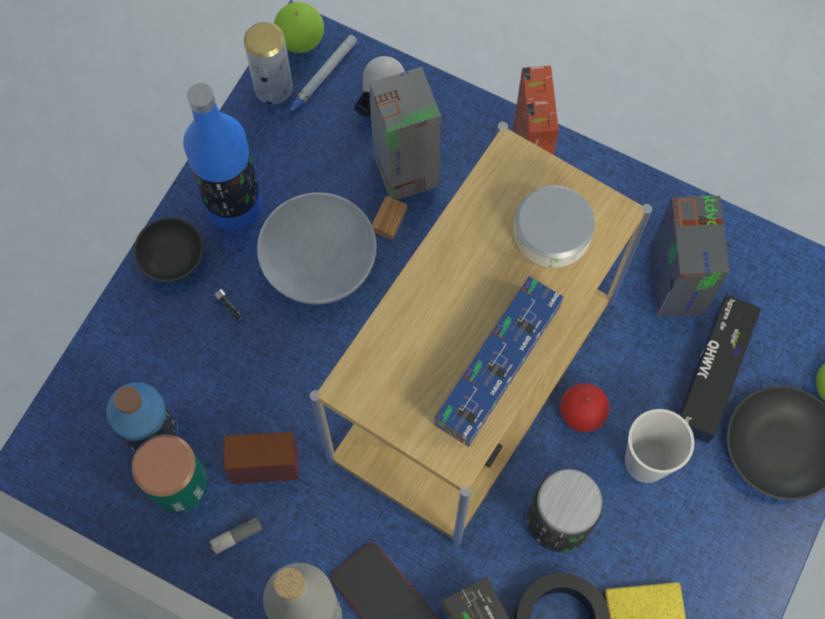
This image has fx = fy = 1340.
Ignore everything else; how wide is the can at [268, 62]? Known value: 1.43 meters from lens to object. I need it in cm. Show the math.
Distance from the camera ≈ 143.0 cm, as given
Edges: (250, 67), (287, 59)
Apparent size = √((287 - 250)² + (67 - 59)²) = 38 px
Physical size = distance from the camera × apparent size / focal length = 143.0 × 38 / 1340 = 4.1 cm
